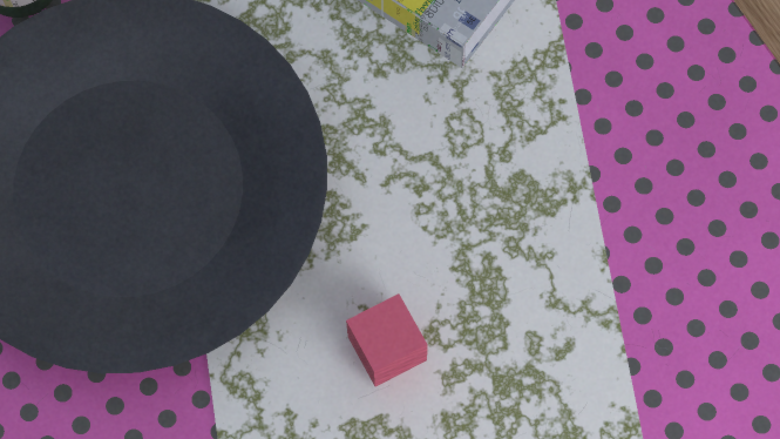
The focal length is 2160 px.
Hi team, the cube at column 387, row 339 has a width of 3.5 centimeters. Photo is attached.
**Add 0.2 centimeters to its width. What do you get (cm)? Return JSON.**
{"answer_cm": 3.7}

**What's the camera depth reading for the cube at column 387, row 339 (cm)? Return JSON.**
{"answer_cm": 114.5}

